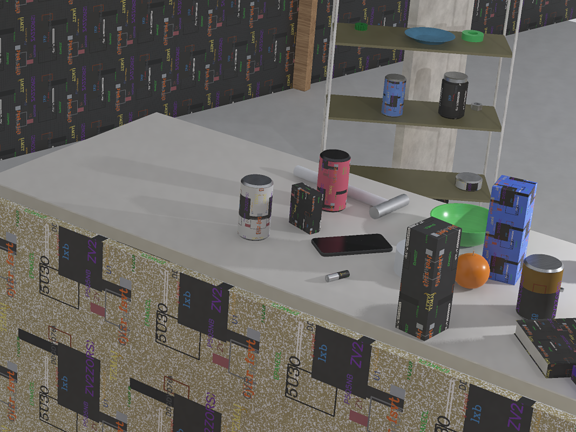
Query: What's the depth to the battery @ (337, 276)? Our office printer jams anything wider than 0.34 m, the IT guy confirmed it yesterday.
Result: 2.66 m.
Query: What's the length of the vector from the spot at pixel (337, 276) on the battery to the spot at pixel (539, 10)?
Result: 4.71 m.
